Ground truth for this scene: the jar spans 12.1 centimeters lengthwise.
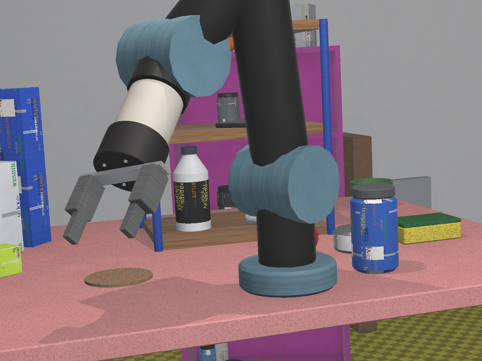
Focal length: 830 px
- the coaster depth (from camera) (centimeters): 115.7
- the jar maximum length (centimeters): 12.1
